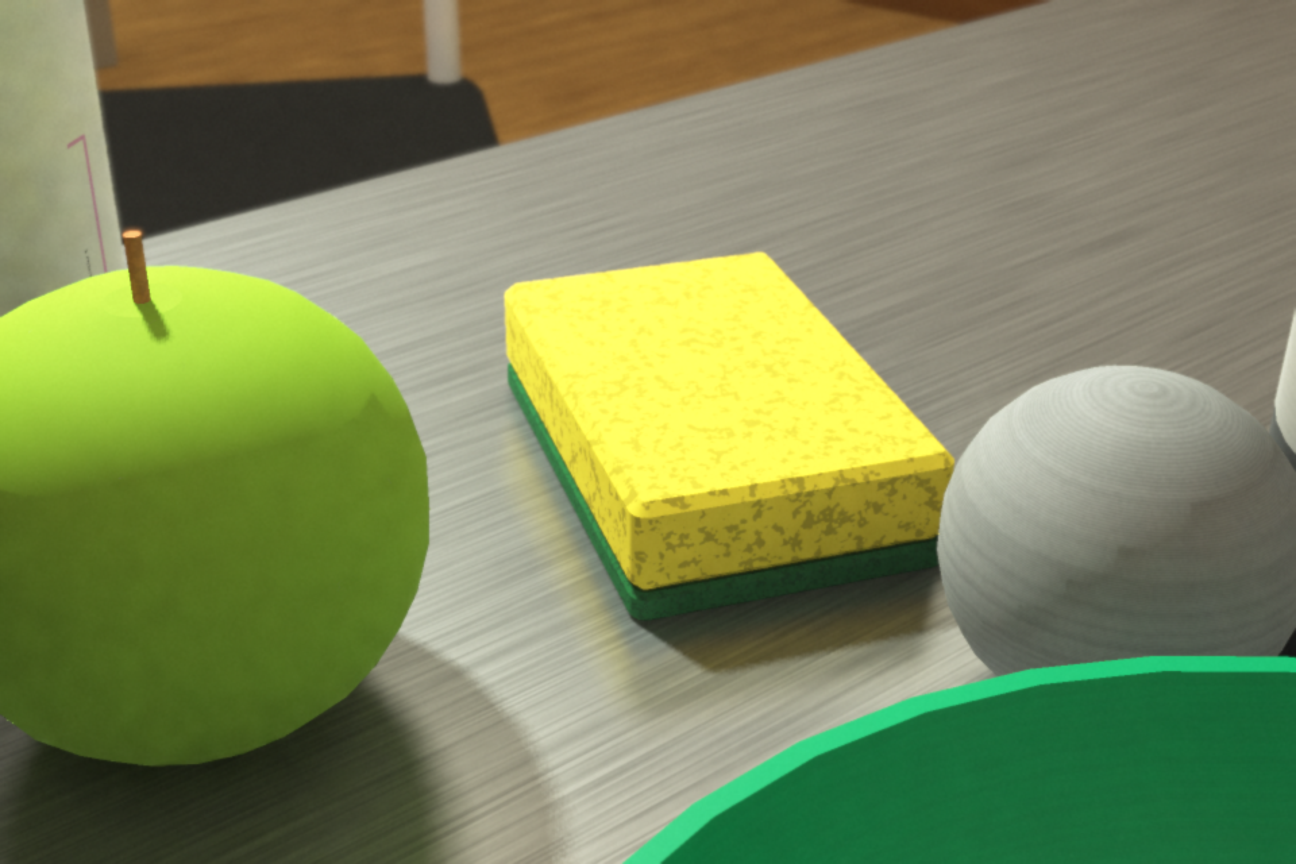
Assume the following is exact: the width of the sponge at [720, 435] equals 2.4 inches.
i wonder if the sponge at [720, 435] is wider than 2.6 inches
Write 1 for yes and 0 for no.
0
